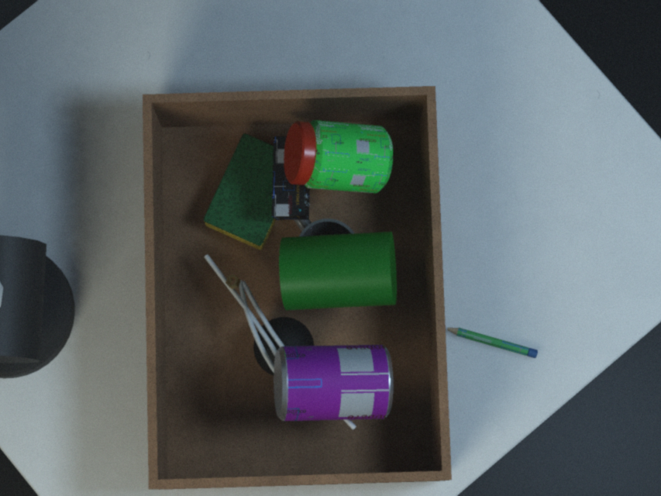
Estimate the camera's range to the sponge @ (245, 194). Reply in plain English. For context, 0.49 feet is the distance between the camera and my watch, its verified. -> Somewhere near 5.9 feet.
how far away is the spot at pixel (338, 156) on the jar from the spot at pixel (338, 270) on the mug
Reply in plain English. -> Close to 0.4 feet.
